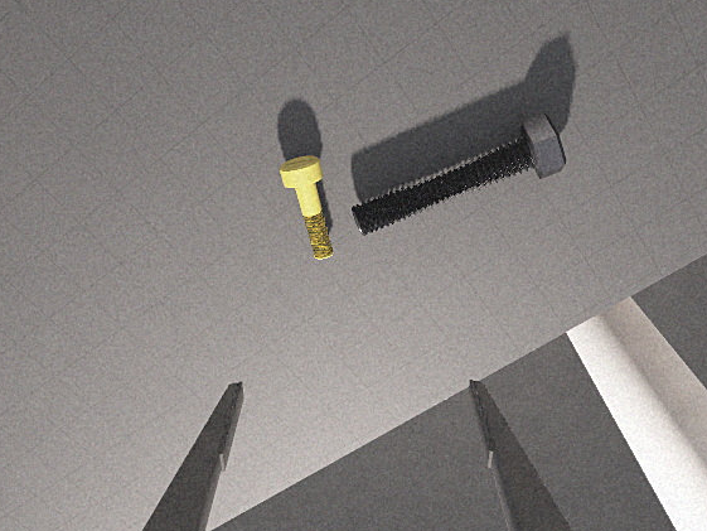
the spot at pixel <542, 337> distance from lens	32.2 cm.
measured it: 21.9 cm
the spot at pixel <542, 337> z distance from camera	21.9 cm.
